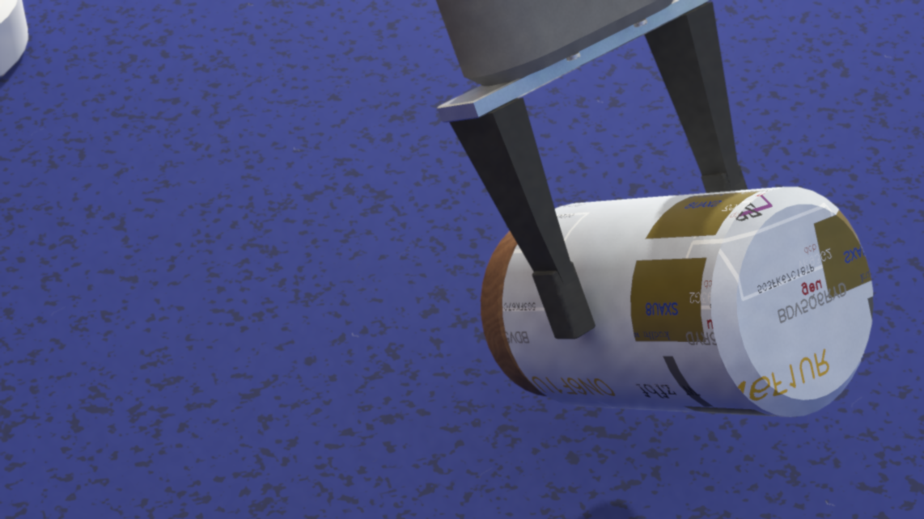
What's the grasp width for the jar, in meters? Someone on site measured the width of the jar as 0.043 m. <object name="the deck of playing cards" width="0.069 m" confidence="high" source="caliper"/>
0.043 m
